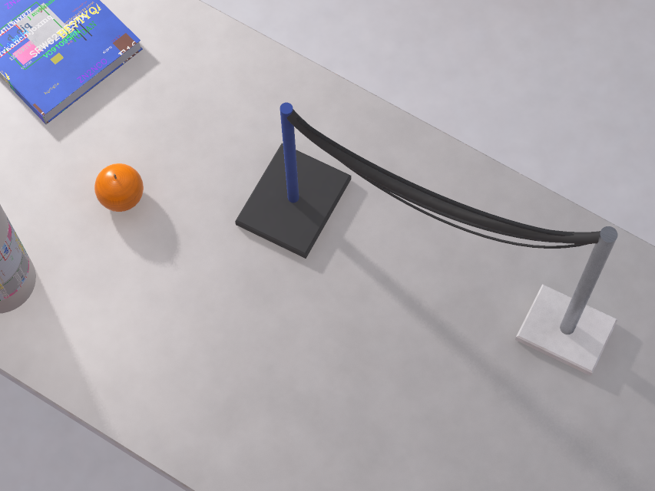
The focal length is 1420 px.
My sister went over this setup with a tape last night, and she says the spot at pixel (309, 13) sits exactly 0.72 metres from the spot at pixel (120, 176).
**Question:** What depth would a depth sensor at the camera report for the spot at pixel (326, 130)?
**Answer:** 1.35 metres

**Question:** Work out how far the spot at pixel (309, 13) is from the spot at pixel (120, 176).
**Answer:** 0.72 metres

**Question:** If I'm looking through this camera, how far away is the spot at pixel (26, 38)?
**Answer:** 1.37 metres

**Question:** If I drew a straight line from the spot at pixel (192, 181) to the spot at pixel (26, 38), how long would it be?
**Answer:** 0.22 metres

